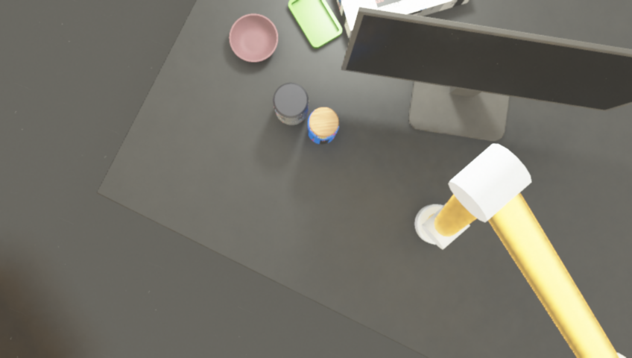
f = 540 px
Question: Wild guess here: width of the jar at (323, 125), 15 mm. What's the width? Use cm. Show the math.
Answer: Depth: about 109.0 cm
Opposite edges: (308, 125), (338, 125)
Span in the image = 338 - 308 = 30 px
Physical span = depth * span in the image / focal length = 109.0 * 30 / 540 = 6.1 cm
